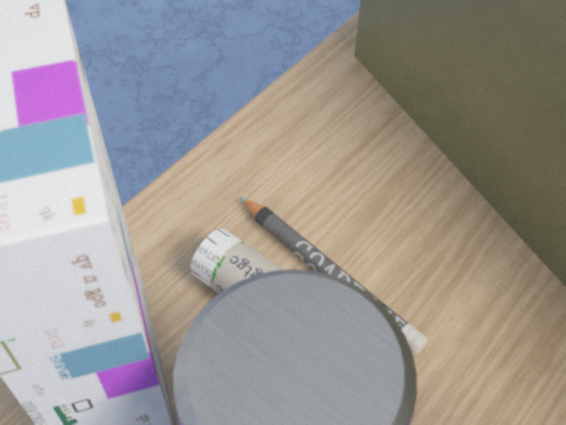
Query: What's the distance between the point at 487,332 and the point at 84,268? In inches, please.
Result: 8.8 inches.
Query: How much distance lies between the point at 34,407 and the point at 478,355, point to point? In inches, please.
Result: 7.8 inches.
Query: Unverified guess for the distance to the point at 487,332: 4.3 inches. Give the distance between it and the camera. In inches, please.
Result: 13.4 inches.
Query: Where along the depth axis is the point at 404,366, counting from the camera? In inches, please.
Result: 7.8 inches.
